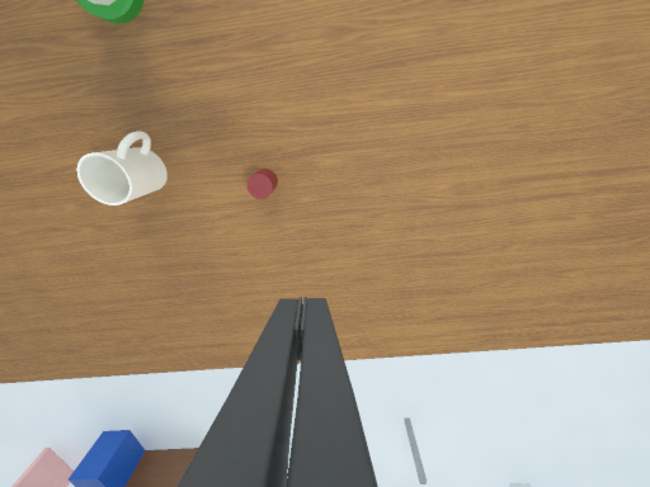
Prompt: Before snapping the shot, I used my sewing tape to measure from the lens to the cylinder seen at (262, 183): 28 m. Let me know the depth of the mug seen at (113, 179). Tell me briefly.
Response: Around 0.386 m.

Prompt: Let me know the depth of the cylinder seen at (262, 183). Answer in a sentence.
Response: 28 m can't be right. It looks like about 0.374 m.

